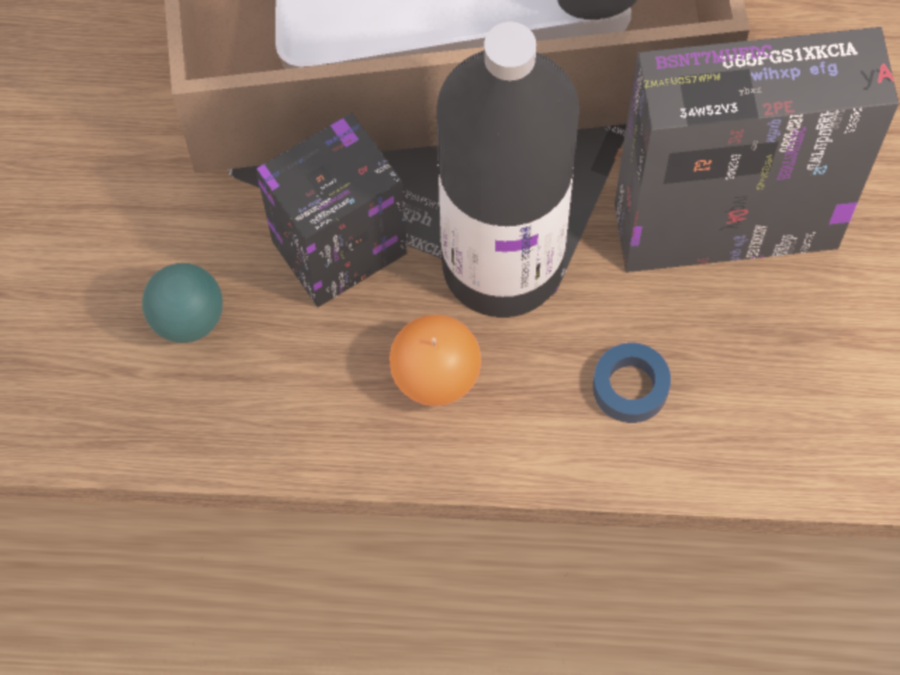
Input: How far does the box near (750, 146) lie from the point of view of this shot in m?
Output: 1.27
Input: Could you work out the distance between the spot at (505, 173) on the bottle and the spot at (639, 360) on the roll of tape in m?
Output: 0.24
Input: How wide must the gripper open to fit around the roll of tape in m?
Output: 0.05
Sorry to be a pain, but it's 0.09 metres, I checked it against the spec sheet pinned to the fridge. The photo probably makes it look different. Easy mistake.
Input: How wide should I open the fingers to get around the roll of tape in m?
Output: 0.09
